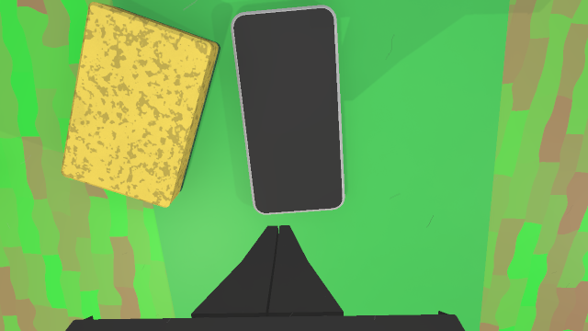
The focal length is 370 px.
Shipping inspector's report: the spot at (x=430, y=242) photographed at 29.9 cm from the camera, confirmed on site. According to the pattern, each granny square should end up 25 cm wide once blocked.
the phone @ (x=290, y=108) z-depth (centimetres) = 25.9
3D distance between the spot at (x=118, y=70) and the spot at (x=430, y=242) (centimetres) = 25.7
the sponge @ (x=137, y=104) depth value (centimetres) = 23.5
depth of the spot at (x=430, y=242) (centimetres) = 29.9
